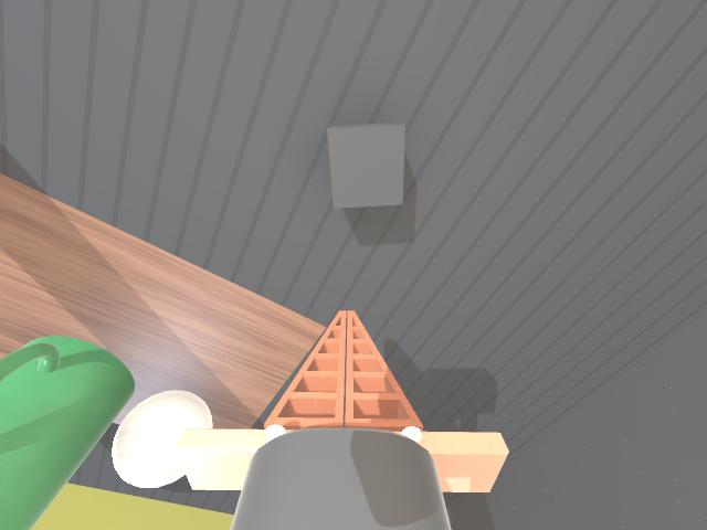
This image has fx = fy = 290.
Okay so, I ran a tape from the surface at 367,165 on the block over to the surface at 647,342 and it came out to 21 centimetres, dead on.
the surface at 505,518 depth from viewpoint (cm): 27.6
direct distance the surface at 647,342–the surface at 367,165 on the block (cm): 21
